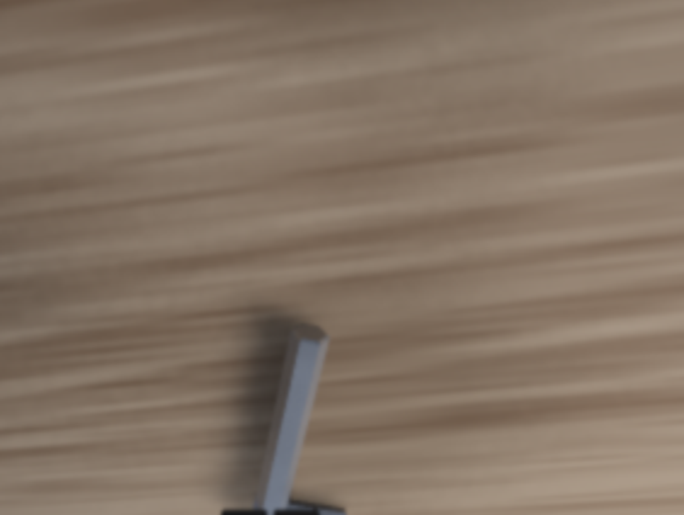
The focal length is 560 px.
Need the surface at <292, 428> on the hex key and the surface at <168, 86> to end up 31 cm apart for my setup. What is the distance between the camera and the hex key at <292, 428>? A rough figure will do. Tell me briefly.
Maybe 15 cm.
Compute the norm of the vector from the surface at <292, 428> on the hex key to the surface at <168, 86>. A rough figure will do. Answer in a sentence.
It's about 9 cm.
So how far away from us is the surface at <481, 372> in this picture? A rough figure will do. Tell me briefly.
Approximately 15 cm.
